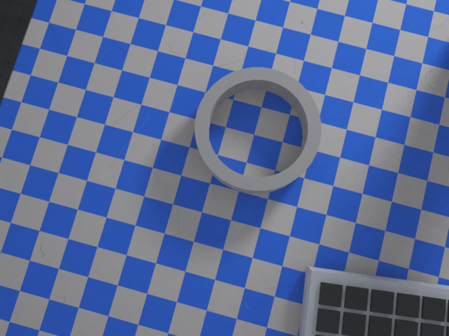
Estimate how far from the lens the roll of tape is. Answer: Its depth is about 35.2 cm.
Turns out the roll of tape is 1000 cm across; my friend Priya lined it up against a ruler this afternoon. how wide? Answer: That 1000 cm doesn't fit this picture. I'd estimate 9.6 cm.
